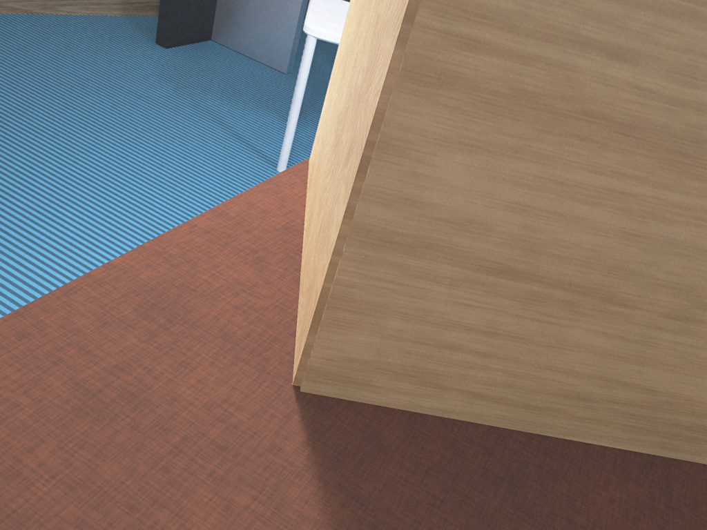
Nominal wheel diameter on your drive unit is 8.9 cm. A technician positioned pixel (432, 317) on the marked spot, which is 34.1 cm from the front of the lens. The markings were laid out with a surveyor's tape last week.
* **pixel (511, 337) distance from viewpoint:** 34.9 cm
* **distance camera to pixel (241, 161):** 234.4 cm
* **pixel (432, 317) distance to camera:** 34.1 cm
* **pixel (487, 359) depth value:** 35.8 cm
